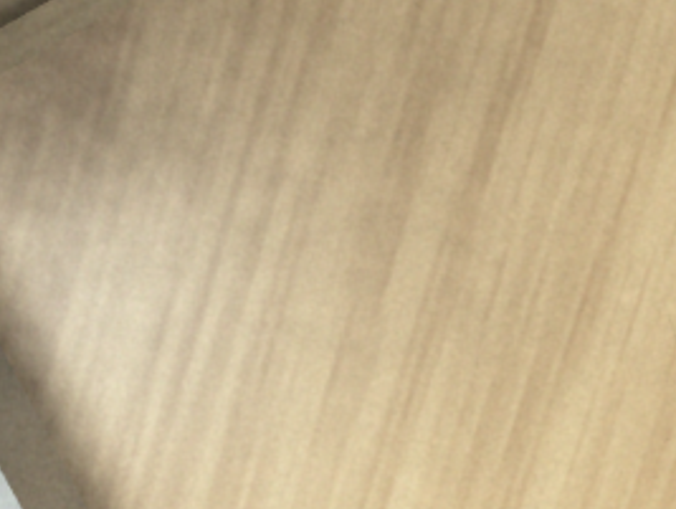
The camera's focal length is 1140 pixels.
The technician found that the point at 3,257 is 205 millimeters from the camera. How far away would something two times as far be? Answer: 410 millimeters
